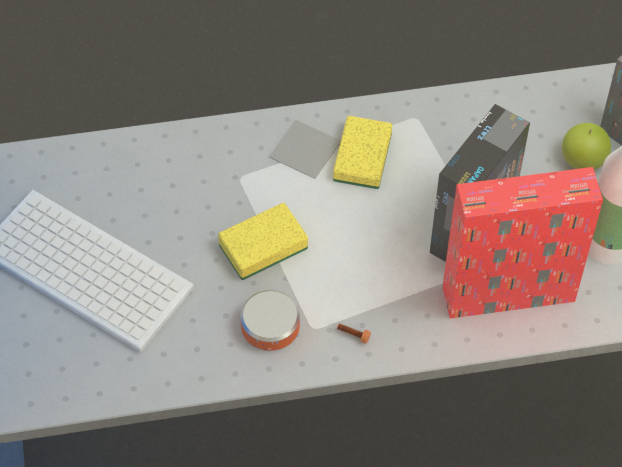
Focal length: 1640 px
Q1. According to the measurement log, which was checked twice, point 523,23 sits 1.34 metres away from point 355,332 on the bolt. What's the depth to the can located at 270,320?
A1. The can located at 270,320 is at a depth of 2.34 metres.

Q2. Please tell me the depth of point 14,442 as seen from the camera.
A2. The camera sees point 14,442 at a depth of 2.8 metres.

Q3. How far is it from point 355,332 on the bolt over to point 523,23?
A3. The straight-line distance between point 355,332 on the bolt and point 523,23 is 1.34 metres.

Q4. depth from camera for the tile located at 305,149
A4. The tile located at 305,149 has a depth from the camera of 2.55 metres.

